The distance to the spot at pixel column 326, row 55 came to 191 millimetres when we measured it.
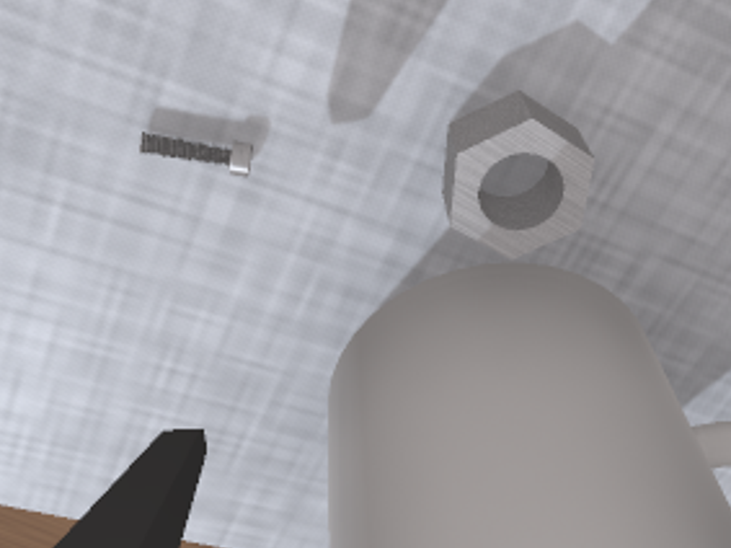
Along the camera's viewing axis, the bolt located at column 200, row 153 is 197 millimetres out.
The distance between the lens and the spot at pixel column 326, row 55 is 191 millimetres.
